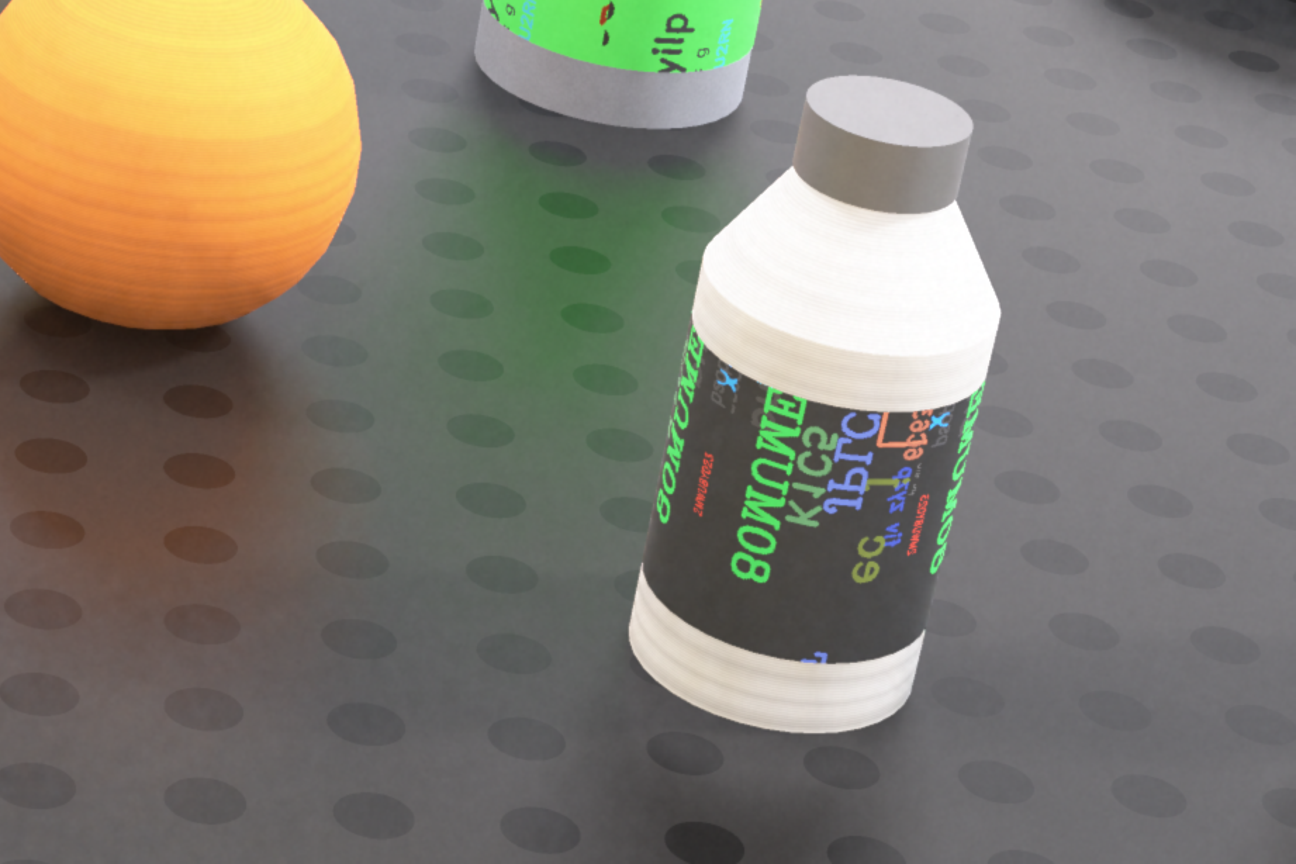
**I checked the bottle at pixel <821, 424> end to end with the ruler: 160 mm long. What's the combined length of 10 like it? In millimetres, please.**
1600

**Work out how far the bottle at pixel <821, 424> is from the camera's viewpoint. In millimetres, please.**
935

